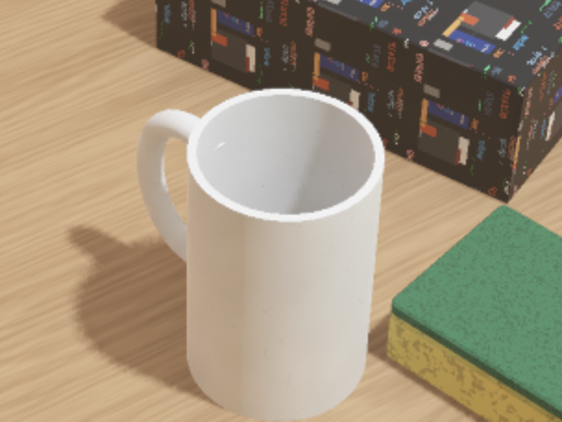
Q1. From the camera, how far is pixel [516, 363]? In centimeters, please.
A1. 66.8 cm

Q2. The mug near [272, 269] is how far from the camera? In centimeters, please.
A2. 63.2 cm

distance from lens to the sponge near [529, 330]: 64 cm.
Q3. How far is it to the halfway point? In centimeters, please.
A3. 32 cm

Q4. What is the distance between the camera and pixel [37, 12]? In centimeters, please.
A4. 80 cm

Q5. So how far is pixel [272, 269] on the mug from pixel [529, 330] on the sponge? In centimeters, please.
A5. 9.9 cm

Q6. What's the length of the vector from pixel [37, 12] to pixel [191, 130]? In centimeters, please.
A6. 19.5 cm

